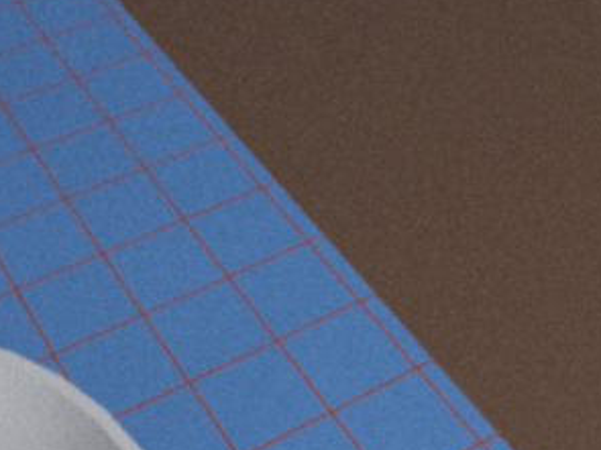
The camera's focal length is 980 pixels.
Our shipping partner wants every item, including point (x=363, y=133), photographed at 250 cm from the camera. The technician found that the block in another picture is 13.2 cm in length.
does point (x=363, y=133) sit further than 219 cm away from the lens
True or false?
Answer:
false
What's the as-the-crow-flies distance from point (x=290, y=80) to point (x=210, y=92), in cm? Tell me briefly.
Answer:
The segment joining point (x=290, y=80) and point (x=210, y=92) has a length of 12.2 cm.
